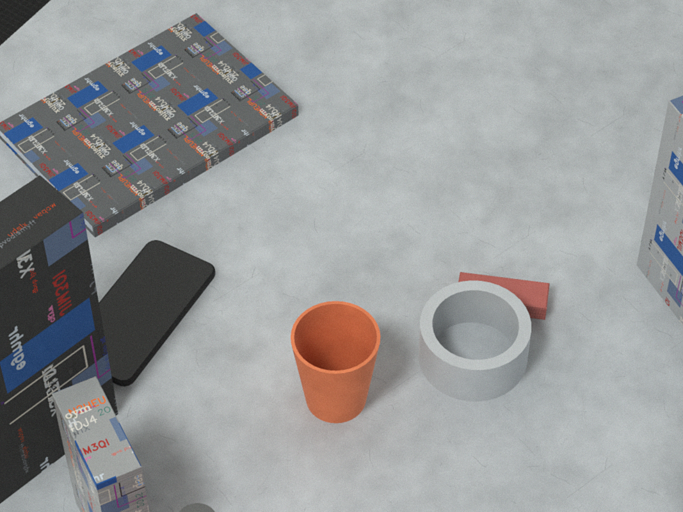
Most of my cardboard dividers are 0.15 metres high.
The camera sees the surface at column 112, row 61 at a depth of 1.88 metres.
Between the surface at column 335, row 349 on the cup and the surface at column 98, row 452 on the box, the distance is 0.29 metres.
